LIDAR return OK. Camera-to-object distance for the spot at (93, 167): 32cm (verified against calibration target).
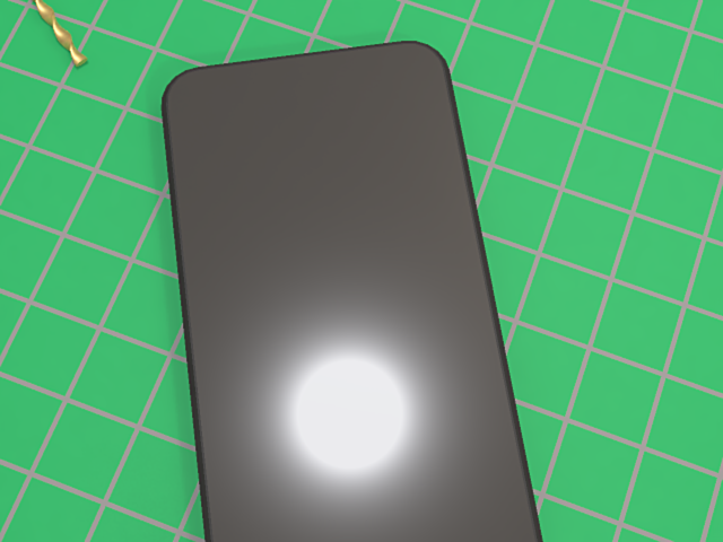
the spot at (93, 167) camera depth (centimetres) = 32
